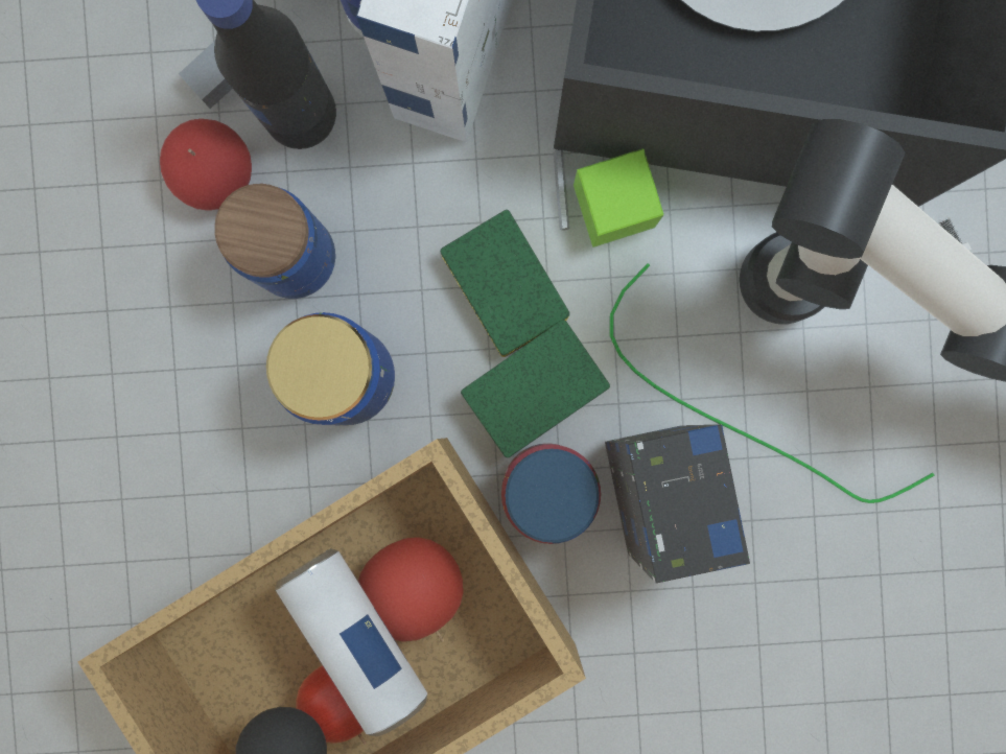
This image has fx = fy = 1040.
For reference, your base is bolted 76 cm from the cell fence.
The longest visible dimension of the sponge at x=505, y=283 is 9.9 cm.
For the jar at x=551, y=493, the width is 7.1 cm.
